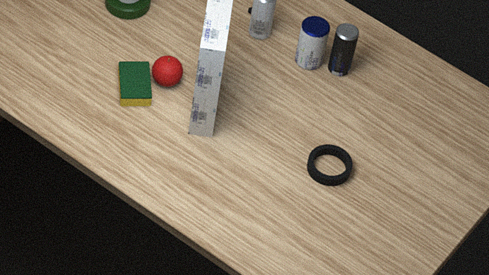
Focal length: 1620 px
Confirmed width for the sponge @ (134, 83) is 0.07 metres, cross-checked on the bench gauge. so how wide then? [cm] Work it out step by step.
True span = 7.0 cm (as stated)
There's nothing to calculate: the width is 7.0 cm.
